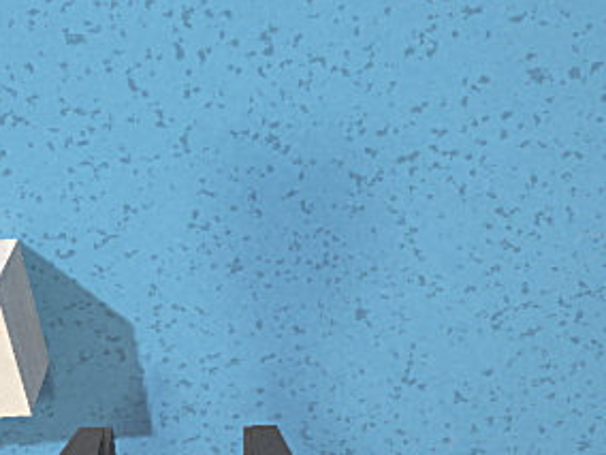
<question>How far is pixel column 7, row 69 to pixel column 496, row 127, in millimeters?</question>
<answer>101 mm</answer>
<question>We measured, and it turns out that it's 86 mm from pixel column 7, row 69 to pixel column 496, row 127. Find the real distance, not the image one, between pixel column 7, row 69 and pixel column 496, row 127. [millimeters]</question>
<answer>86 mm</answer>
